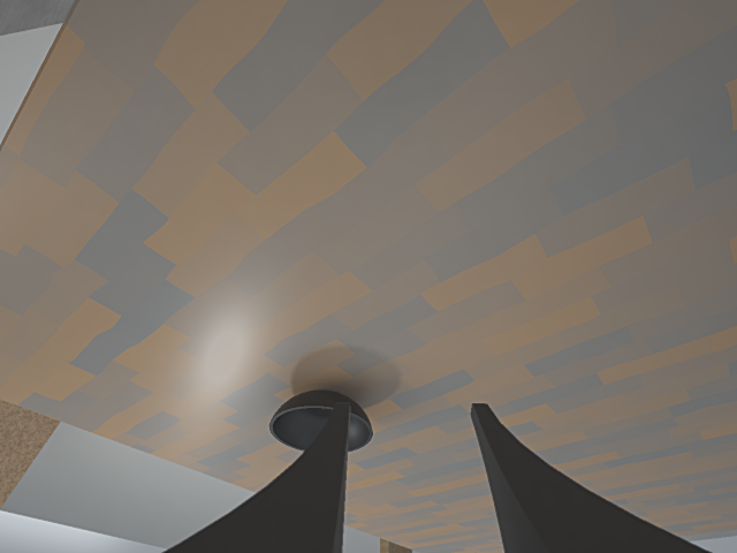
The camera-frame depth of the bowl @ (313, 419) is 35 cm.
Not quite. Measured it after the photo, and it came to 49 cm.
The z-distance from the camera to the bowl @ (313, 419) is 49 cm.
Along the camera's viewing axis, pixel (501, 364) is 40.8 cm out.
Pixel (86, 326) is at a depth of 38.4 cm.
